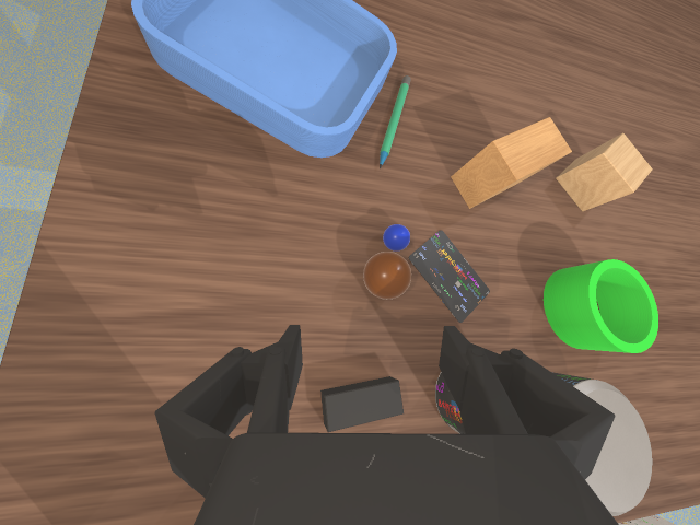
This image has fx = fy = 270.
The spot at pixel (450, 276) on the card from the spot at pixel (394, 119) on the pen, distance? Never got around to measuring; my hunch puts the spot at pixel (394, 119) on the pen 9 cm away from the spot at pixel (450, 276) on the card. 18.1 cm
